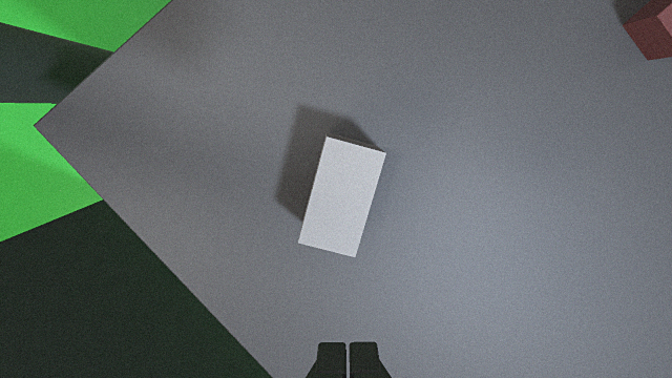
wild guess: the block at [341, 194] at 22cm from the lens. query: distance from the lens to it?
33.3cm
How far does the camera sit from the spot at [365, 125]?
38.3cm
